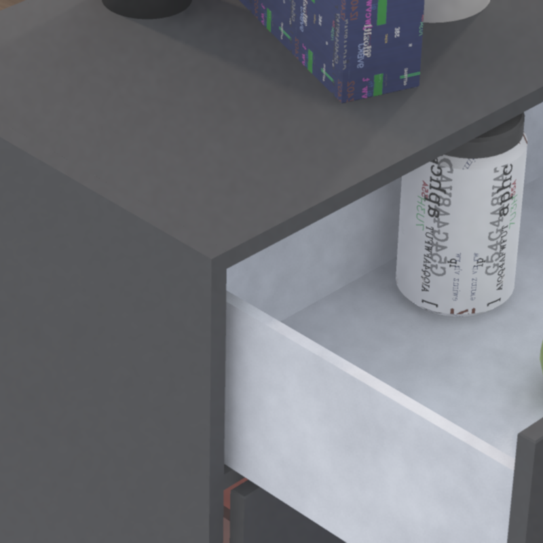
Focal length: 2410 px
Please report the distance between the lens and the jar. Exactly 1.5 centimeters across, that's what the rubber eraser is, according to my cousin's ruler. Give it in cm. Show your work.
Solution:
True size ≈ 7.7 cm
Endpoints: (400, 206), (520, 217)
Size in pixels = √((520 − 400)² + (217 − 206)²) = 121 px
Depth = focal length × true size / size in pixels = 2410 × 7.7 / 121 = 153.4 cm
